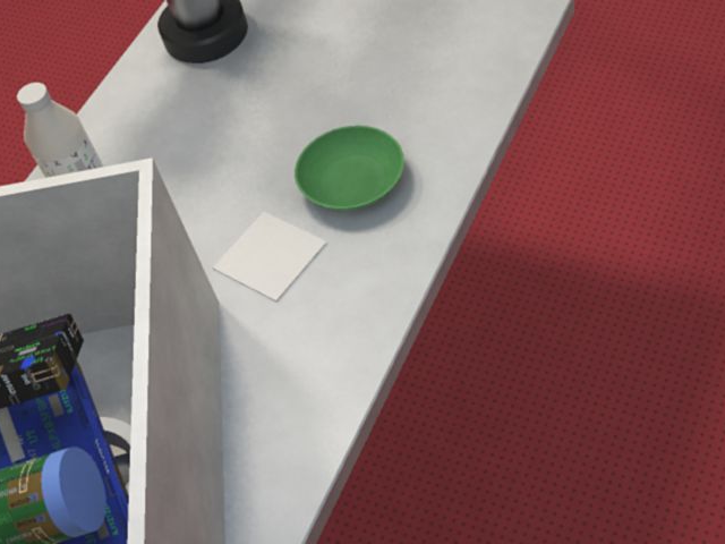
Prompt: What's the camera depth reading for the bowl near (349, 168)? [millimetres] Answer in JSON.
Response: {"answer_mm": 1250}

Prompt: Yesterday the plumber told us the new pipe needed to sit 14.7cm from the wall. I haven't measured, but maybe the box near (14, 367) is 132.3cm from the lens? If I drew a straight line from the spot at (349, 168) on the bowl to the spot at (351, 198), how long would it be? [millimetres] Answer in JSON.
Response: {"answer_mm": 45}

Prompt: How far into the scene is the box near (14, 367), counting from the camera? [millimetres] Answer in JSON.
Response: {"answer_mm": 891}

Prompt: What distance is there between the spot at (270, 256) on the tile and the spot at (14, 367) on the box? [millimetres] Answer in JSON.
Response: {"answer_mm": 362}

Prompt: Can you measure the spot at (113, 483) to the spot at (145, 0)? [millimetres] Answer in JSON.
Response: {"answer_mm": 1750}

